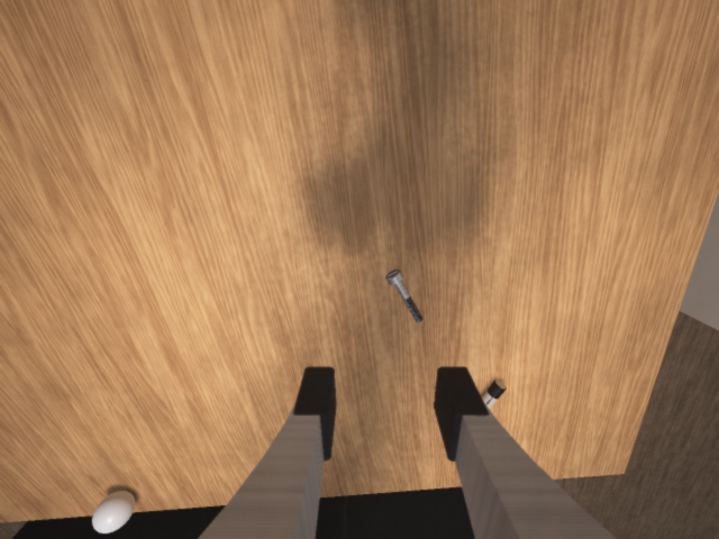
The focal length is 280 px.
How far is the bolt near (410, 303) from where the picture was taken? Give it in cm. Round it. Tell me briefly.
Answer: Maybe 20 cm.
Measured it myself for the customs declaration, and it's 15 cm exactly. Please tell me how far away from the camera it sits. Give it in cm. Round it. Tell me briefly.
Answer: 15 cm, going by the figure you gave.
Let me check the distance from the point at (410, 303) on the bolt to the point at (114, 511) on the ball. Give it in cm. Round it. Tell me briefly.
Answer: I get 26 cm.
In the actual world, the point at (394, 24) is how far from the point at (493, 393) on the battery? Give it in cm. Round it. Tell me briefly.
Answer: 19 cm
